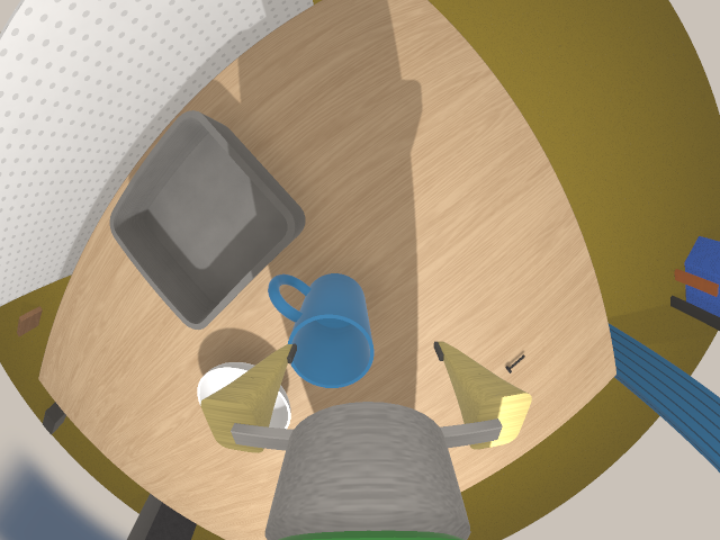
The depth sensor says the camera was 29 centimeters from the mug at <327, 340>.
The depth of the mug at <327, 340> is 29 centimeters.
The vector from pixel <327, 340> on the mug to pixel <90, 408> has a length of 57.3 centimeters.
